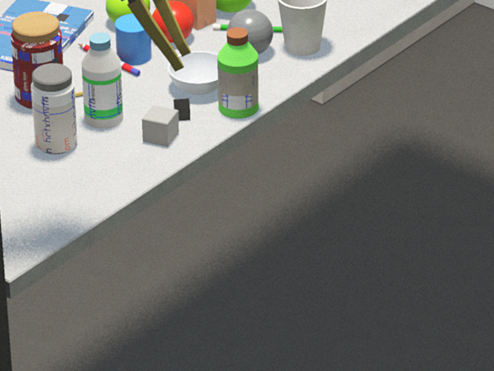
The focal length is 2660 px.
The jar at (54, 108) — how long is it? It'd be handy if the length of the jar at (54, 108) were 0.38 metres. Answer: Somewhere around 0.13 metres.
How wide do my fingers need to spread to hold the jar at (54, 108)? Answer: It's about 0.06 metres across.
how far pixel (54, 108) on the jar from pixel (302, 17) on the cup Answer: It's about 0.43 metres.
